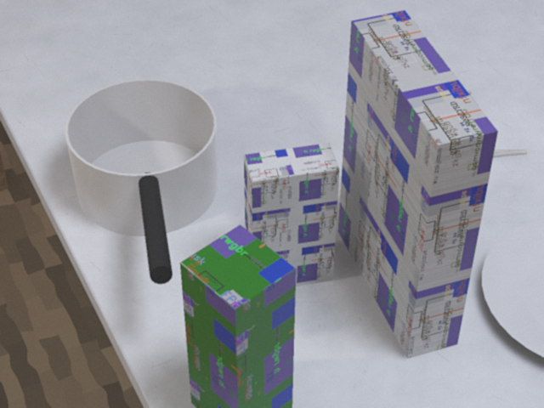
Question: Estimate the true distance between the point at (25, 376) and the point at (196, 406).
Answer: 111.6 centimeters

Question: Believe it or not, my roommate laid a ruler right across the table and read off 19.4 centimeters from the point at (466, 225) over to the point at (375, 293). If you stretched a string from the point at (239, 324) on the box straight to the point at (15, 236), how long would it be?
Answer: 155.3 centimeters

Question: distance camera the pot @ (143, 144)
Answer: 134.5 centimeters

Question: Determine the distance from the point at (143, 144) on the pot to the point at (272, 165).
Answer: 31.3 centimeters

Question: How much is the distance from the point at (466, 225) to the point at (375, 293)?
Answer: 19.4 centimeters

